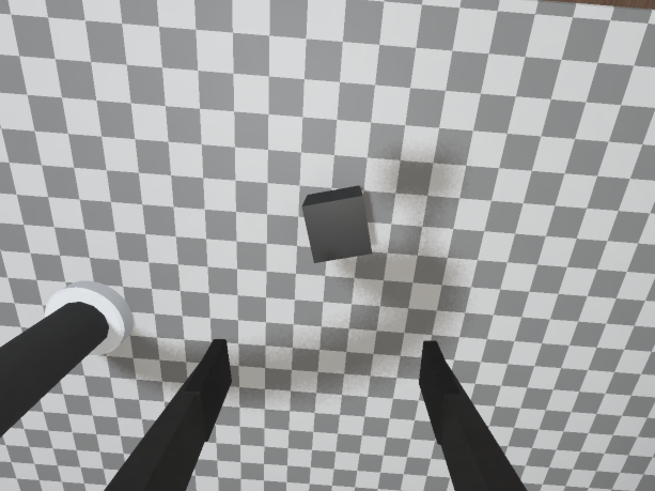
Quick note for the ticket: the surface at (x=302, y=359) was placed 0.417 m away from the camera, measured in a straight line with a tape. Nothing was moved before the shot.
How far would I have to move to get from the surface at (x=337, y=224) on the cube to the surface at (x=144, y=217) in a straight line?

Roughly 0.215 m

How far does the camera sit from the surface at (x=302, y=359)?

0.417 m

